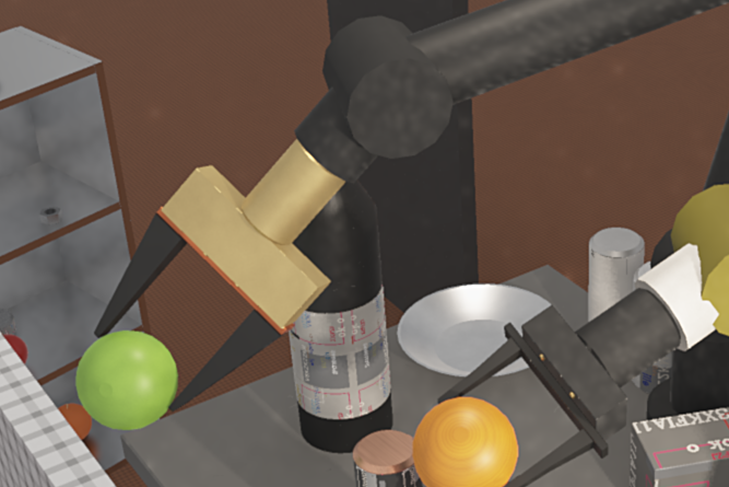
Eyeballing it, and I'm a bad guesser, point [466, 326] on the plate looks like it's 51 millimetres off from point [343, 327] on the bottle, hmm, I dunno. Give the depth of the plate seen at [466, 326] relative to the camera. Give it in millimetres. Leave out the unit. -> 1528
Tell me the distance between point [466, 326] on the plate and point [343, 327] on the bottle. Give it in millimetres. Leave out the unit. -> 259
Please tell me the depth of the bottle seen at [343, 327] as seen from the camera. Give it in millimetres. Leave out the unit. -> 1301
